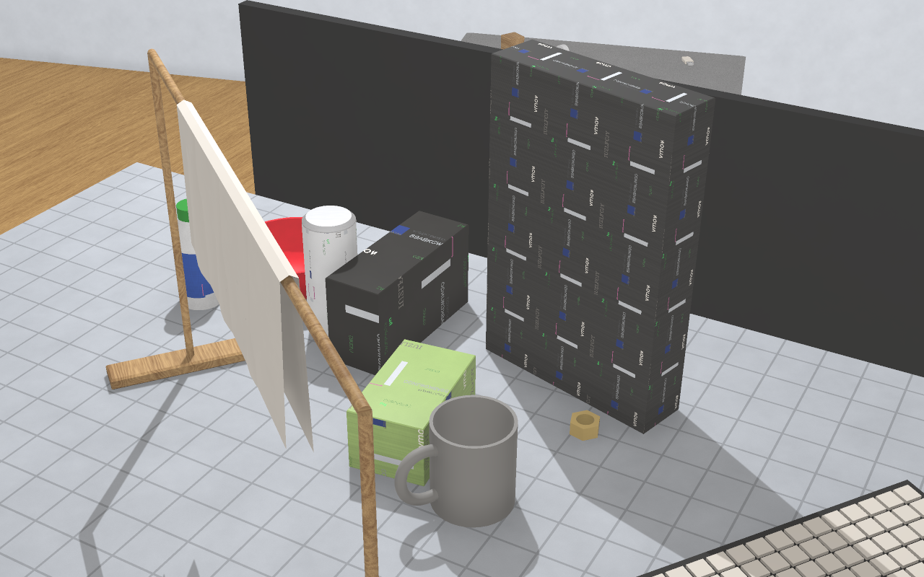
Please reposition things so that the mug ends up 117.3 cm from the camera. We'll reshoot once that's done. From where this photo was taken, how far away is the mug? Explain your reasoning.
True span ≈ 9.3 cm
Edges: (403, 458), (516, 462)
Span in pixels = √((516 − 403)² + (462 − 458)²) = 113 px
Focal length ≈ 1220 px
Depth = focal length × true span ÷ span in pixels = 1220 × 9.3 ÷ 113 = 100.4 cm
